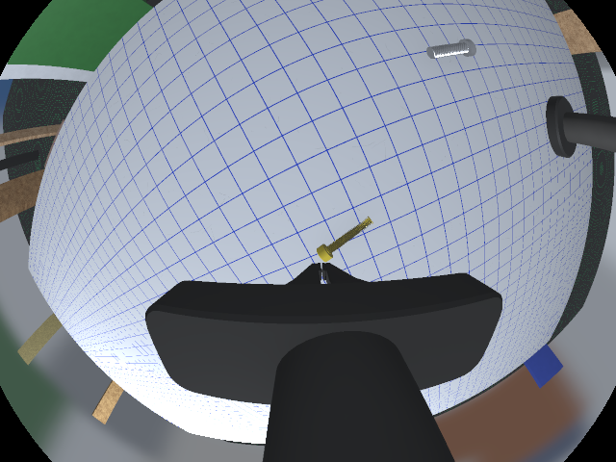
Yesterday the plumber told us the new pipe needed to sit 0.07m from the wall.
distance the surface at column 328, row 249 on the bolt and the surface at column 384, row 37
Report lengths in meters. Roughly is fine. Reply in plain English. Close to 0.2m.
